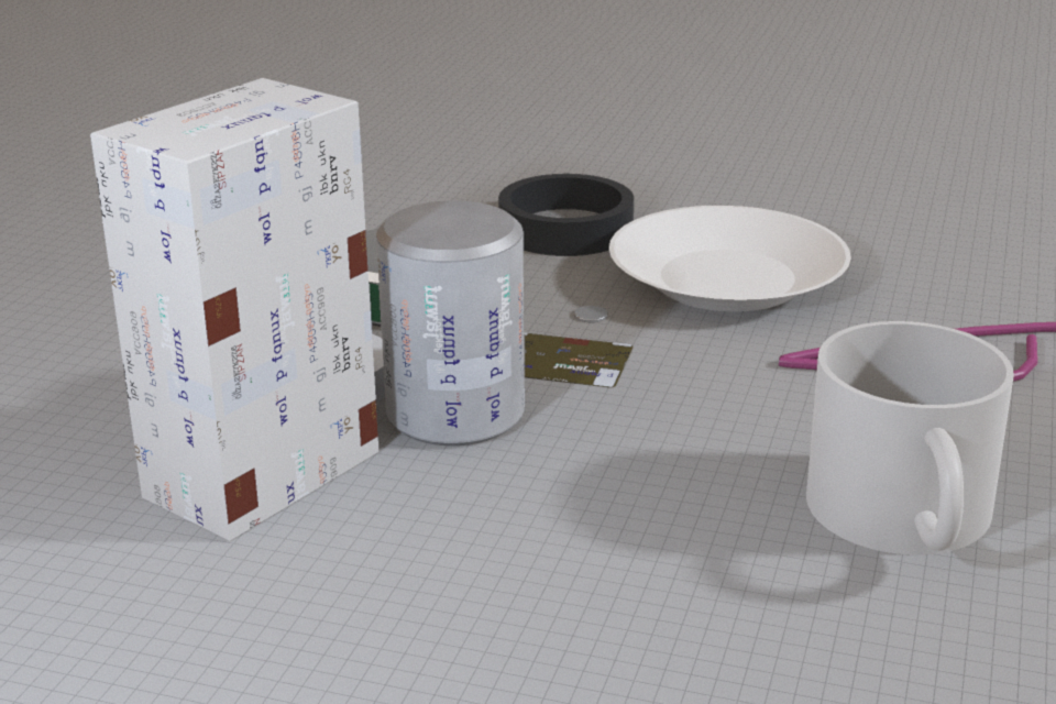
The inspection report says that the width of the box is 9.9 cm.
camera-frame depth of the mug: 56.5 cm
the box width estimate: 9.9 cm
